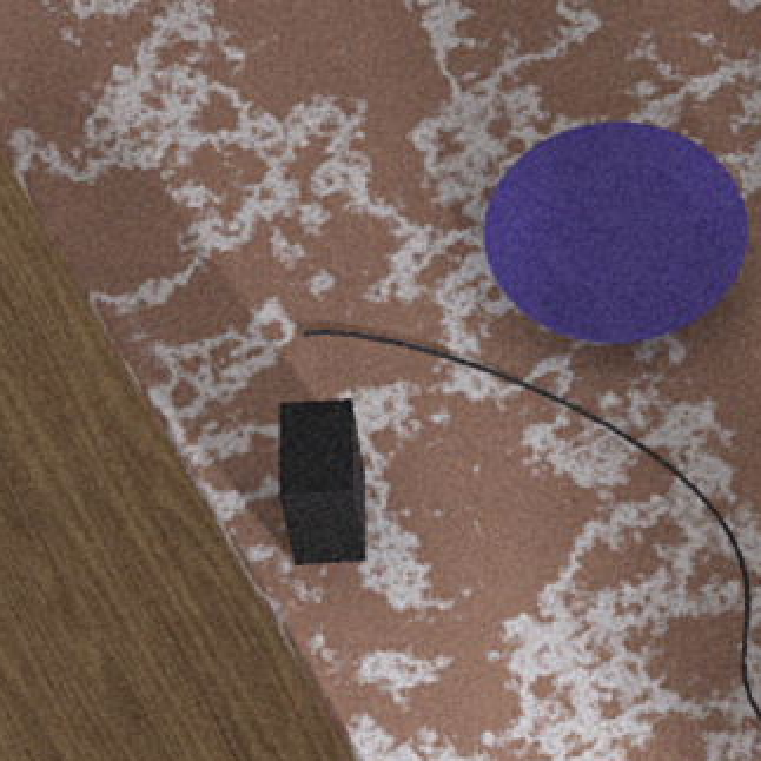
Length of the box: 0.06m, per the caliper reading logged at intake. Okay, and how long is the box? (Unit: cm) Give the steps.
Real span = 6.0 cm (given)
Answer: 6.0 cm
